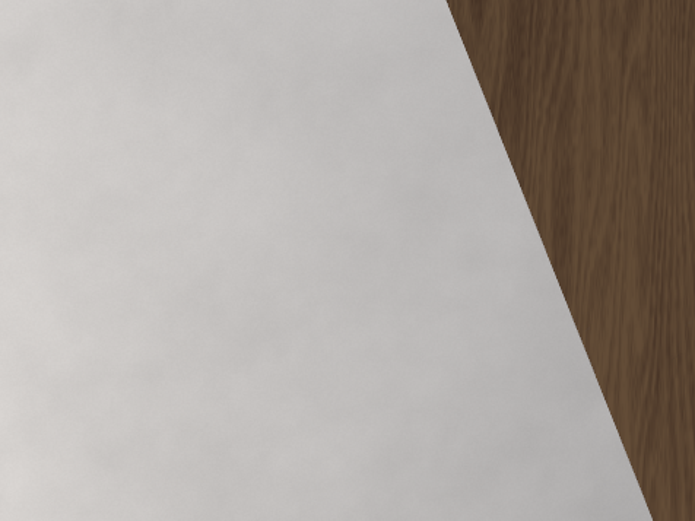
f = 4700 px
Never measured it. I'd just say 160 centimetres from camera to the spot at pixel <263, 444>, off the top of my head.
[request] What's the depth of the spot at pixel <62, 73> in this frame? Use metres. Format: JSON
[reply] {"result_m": 1.63}
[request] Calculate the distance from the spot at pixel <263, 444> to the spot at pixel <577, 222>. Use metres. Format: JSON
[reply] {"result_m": 0.82}
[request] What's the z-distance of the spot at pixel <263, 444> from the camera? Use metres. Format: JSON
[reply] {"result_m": 1.71}
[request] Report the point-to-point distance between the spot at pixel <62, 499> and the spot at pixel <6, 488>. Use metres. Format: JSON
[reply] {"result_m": 0.02}
